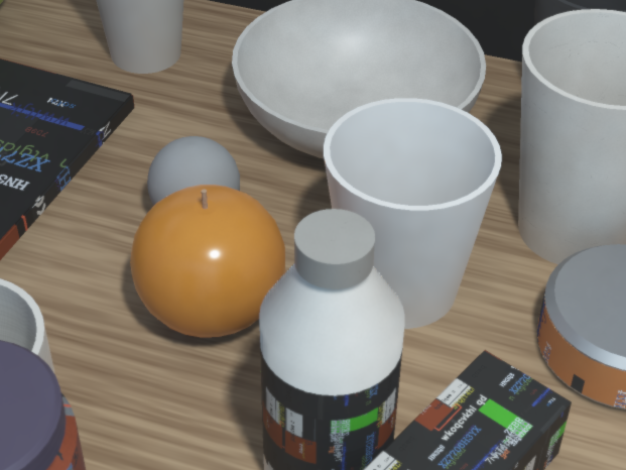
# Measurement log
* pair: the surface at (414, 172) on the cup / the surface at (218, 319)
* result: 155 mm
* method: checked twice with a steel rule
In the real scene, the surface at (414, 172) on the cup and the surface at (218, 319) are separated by 155 mm, point to point.
